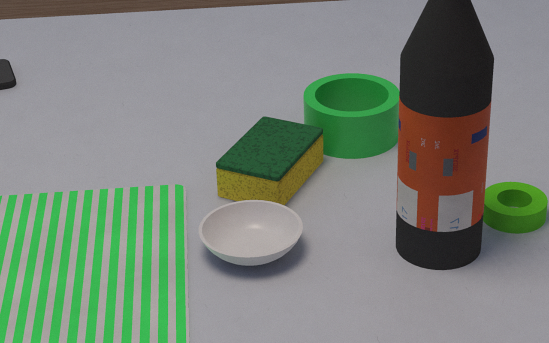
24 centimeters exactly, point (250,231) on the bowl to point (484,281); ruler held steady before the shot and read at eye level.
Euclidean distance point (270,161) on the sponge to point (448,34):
29 centimeters
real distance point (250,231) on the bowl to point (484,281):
24 centimeters
